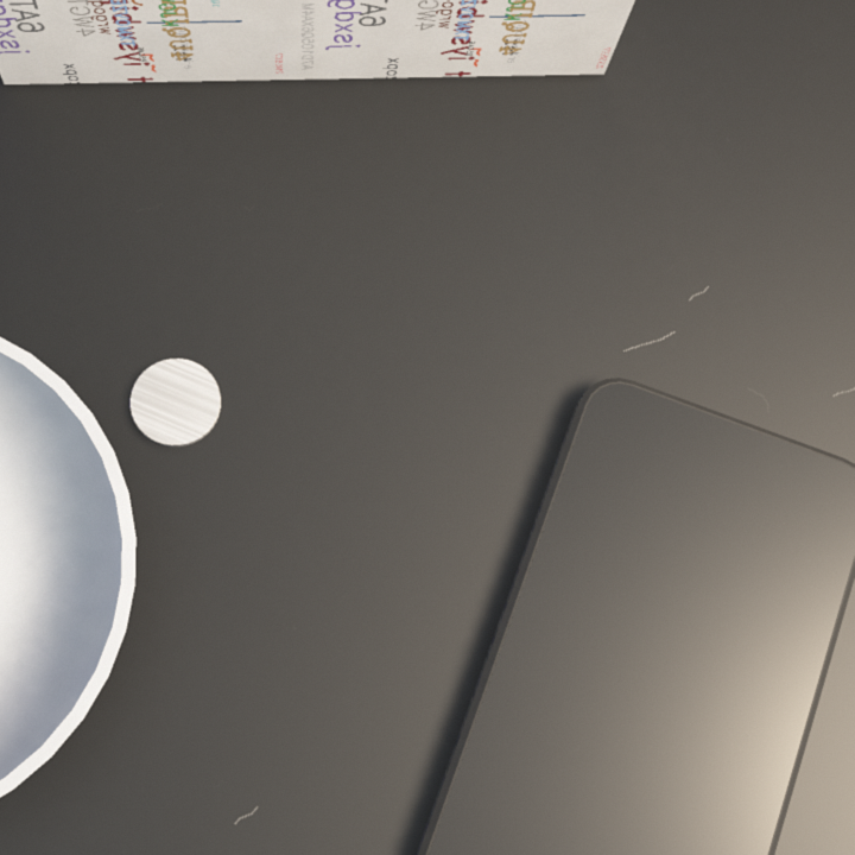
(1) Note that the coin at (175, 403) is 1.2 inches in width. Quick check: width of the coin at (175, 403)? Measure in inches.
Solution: 1.2
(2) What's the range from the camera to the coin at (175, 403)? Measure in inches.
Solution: 18
